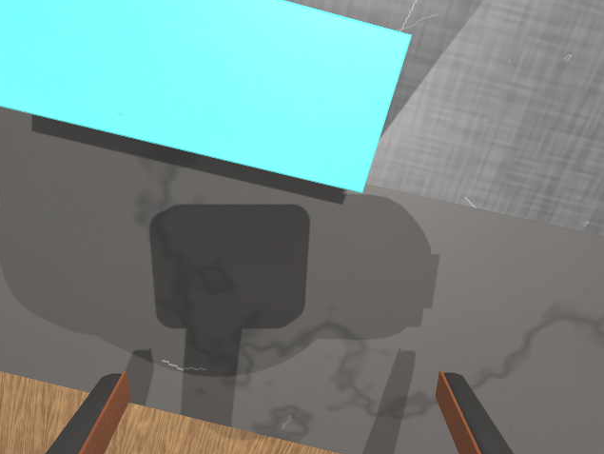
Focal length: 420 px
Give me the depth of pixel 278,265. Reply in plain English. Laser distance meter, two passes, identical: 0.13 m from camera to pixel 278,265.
Using the given value, 0.13 m.

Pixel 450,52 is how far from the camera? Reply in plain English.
It's 0.106 m away.

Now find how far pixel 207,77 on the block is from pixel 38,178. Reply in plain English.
Straight line: 0.066 m.

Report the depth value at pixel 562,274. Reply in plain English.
0.13 m.

